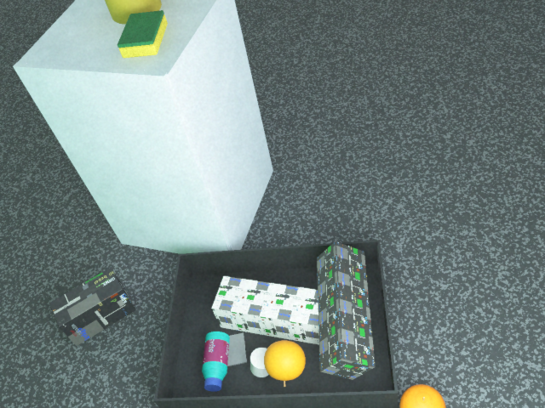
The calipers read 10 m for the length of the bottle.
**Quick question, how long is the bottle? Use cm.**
That 10 m doesn't fit this picture. I'd estimate 10.2 cm.

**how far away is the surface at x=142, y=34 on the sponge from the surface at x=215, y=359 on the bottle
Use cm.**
It's about 56.2 cm.

